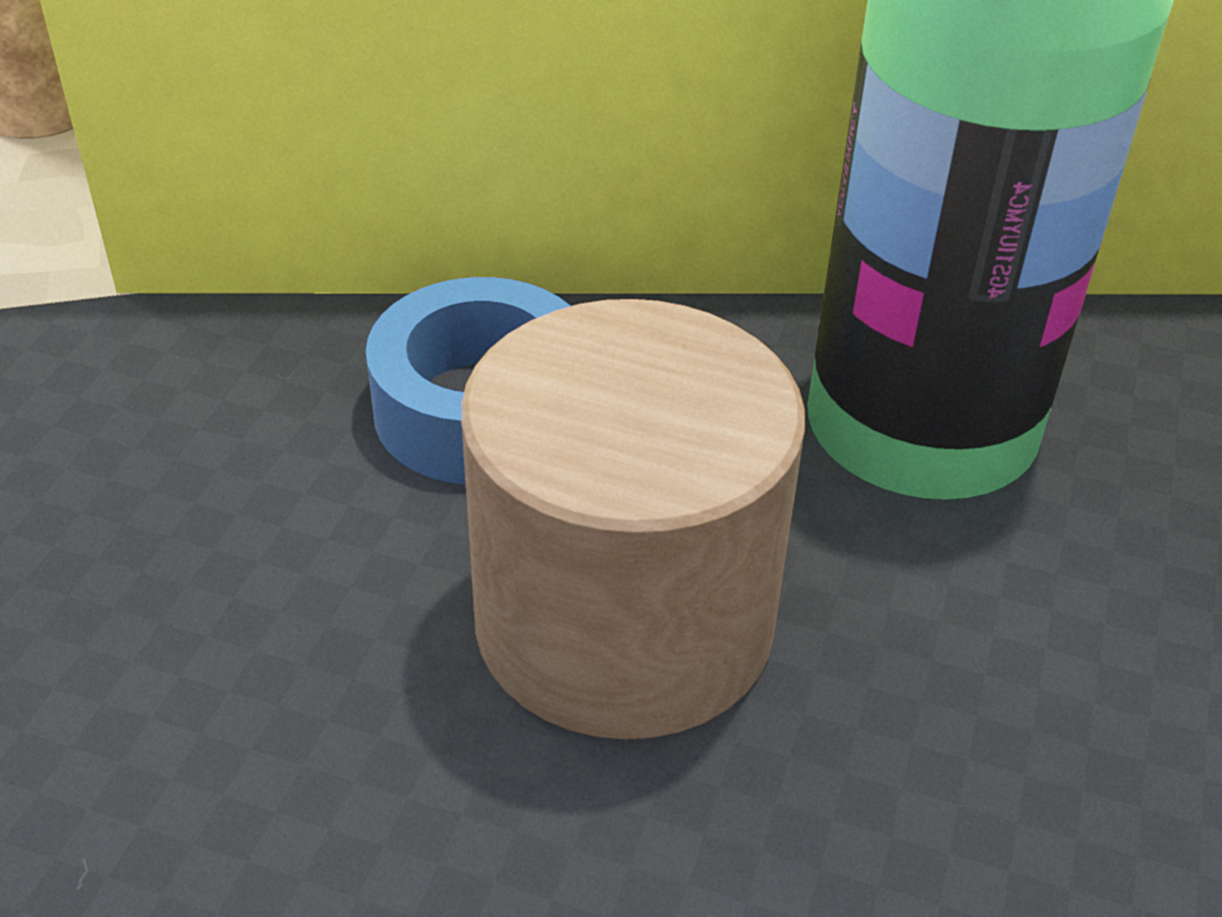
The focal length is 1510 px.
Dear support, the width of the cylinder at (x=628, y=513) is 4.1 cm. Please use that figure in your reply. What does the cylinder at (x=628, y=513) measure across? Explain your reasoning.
Real size ≈ 4.1 cm (your figure)
So the width is 4.1 cm.
